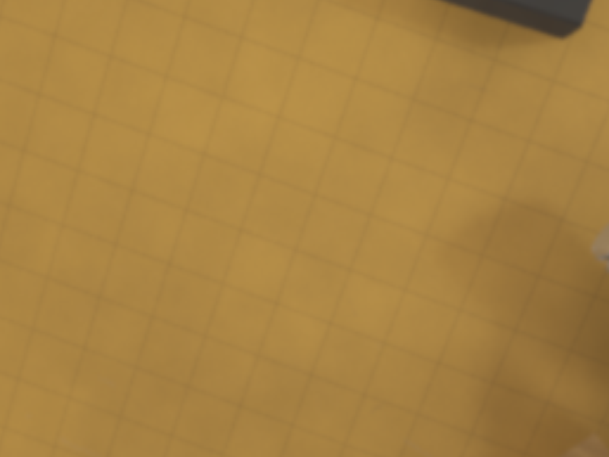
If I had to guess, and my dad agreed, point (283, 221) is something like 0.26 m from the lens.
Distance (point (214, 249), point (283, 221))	0.02 m.
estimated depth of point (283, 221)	0.22 m.
